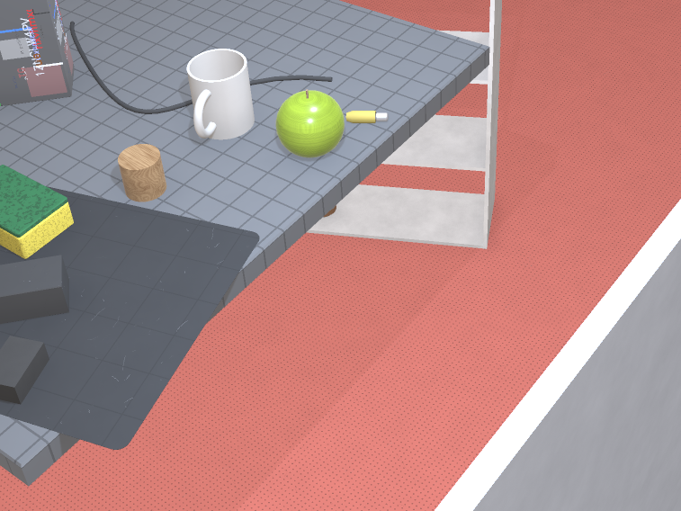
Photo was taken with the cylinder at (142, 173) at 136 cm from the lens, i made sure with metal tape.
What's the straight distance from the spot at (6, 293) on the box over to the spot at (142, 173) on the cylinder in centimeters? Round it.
24
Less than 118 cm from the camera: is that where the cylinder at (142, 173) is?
No.
